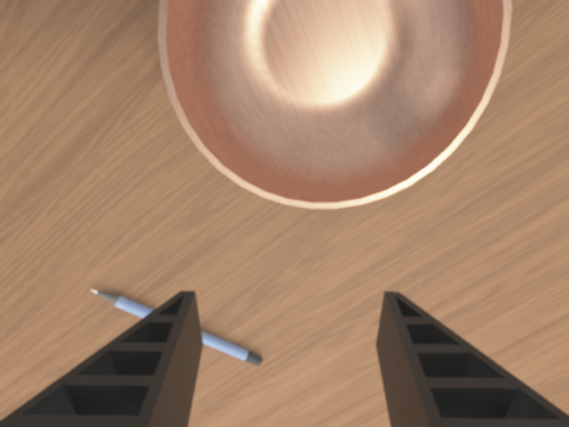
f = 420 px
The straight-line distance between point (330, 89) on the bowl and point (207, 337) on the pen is 17.9 centimetres.
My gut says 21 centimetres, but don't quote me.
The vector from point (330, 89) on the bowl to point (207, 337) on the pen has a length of 17.9 centimetres.
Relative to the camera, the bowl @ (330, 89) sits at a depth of 20.6 centimetres.
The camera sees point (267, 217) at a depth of 24.5 centimetres.
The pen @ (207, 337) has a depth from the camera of 28.3 centimetres.
